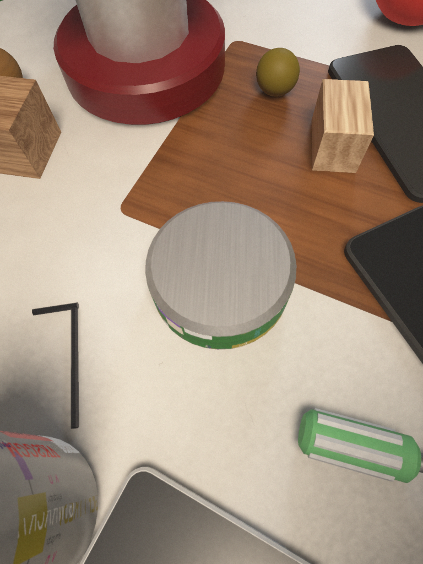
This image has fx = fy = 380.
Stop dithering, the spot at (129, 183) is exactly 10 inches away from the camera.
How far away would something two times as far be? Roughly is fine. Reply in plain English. It works out to 20 inches.
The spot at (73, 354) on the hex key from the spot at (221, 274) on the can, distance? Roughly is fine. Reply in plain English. It comes to 4 inches.
